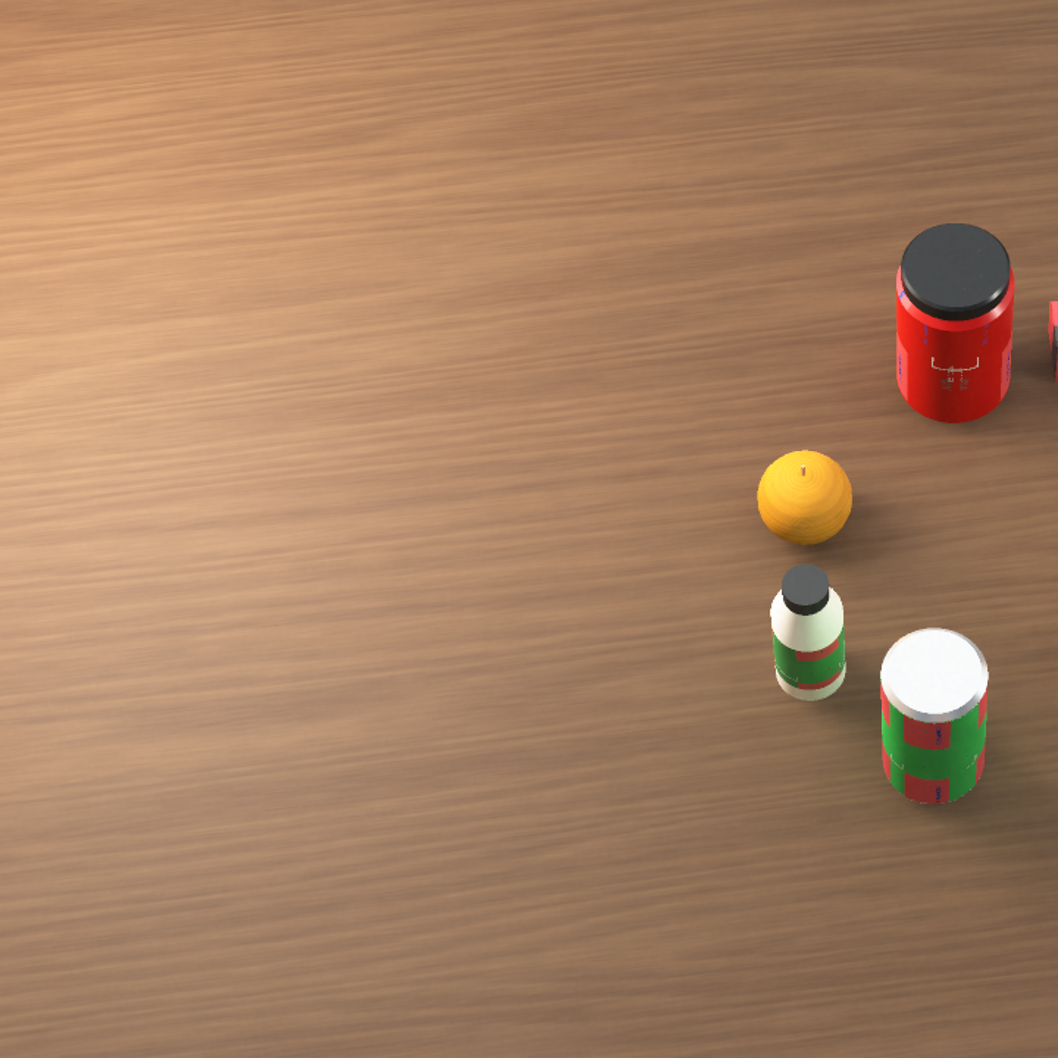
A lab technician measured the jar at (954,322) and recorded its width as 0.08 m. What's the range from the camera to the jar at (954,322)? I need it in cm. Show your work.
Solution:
Actual size = 8.0 cm (as stated)
Edges: (897, 323), (1011, 323)
Size in the image = 1011 - 897 = 114 px
Focal length: about 2910 px
Distance = focal length * actual size / size in the image = 2910 * 8.0 / 114 = 204.2 cm
